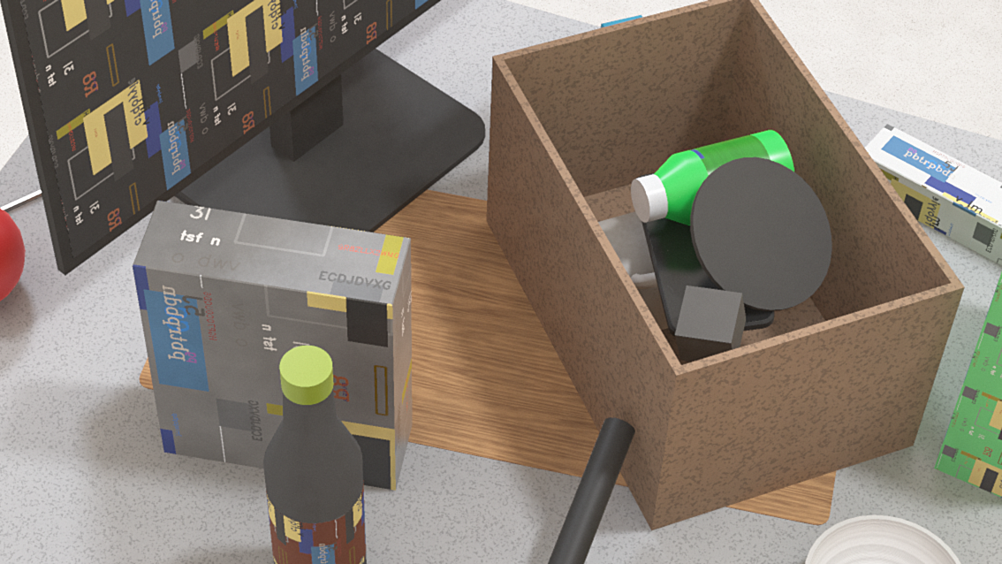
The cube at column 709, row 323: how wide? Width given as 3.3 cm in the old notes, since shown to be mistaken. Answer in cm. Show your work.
Distance from the camera ~ 126.5 cm
Endpoints: (677, 322), (742, 330)
Span in the image = sqrt((742 - 677)**2 + (330 - 322)**2) = 65 px
Focal length ~ 1990 px
Actual span = distance from the camera * span in the image / focal length = 126.5 * 65 / 1990 = 4.1 cm
